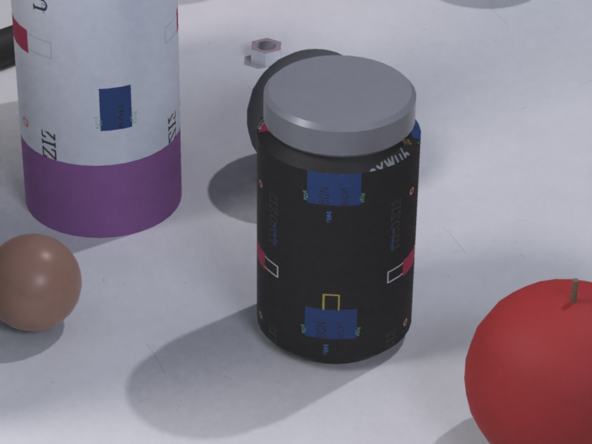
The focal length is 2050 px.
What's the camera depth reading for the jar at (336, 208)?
83.5 centimetres

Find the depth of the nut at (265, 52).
110.5 centimetres

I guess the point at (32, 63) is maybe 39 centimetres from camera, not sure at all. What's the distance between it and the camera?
92.8 centimetres

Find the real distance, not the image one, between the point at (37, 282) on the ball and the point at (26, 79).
11 centimetres

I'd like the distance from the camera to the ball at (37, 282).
87.7 centimetres

